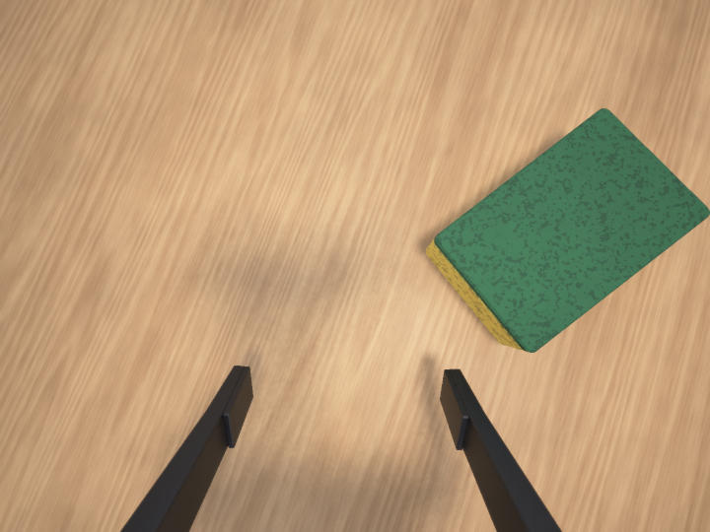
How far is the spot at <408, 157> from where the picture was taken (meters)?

0.196 m

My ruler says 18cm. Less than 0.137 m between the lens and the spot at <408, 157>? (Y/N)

N

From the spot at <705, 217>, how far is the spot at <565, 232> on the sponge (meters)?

0.054 m

